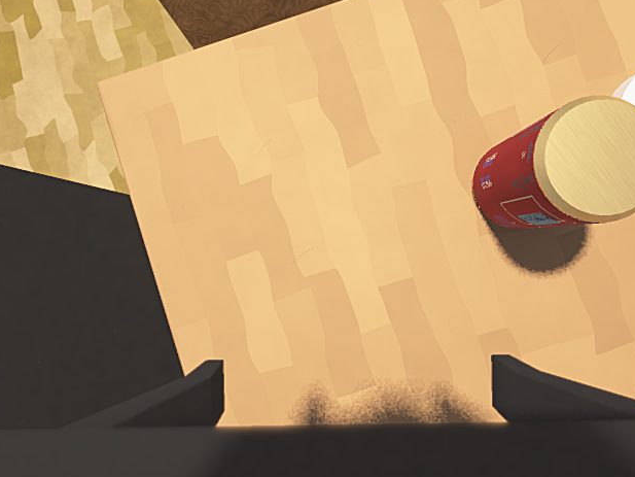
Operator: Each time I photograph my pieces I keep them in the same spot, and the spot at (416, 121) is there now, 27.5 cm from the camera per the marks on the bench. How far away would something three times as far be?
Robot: 82.5 cm
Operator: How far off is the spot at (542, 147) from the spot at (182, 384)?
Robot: 18.1 cm
